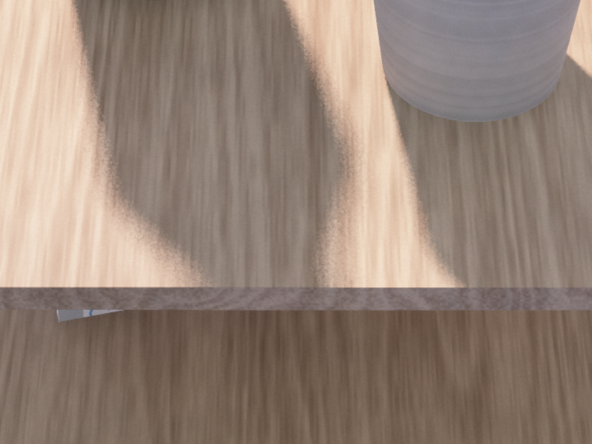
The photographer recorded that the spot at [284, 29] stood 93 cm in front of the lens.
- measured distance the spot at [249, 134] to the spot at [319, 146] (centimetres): 2.5
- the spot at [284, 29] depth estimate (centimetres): 93
